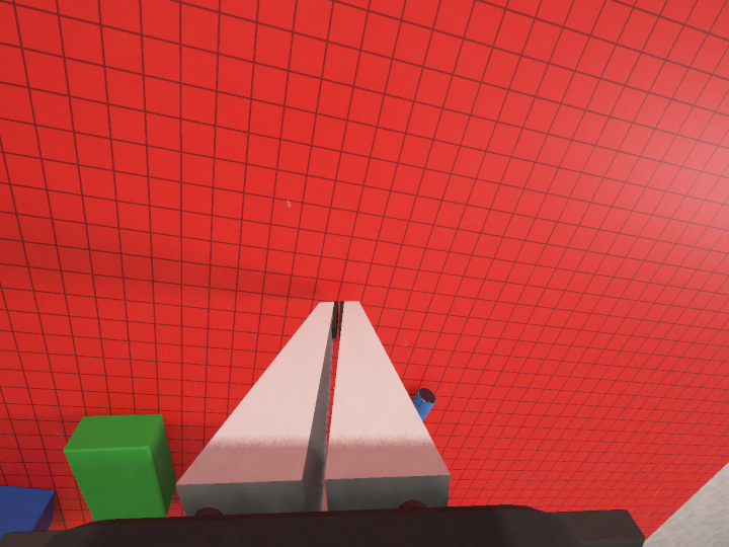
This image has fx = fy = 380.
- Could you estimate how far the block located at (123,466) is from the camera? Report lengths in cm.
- 17.3 cm.
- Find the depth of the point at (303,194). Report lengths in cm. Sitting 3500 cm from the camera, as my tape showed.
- Roughly 14.1 cm. The 3500 cm figure must have the wrong number or unit.
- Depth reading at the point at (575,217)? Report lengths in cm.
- 16.1 cm.
